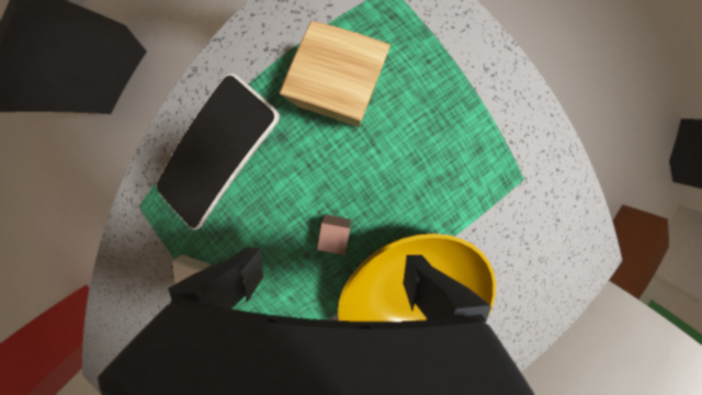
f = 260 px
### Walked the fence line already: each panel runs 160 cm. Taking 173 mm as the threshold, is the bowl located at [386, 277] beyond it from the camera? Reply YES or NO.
YES

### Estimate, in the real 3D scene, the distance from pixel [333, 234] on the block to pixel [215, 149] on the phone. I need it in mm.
129 mm

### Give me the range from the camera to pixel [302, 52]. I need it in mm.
145 mm

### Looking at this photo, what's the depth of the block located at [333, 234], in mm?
197 mm

